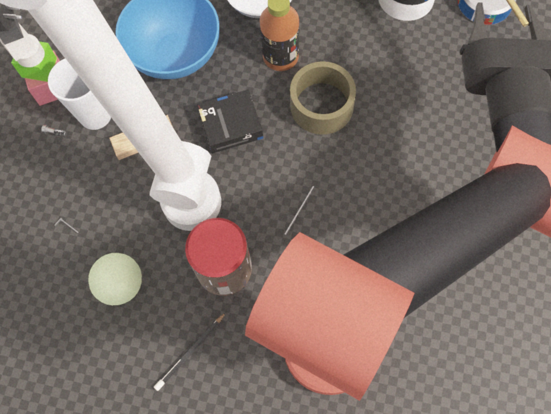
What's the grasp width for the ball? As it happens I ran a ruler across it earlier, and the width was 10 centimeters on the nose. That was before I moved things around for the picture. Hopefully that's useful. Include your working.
Actual size: about 10.0 cm (as stated)
Answer: 10.0 cm
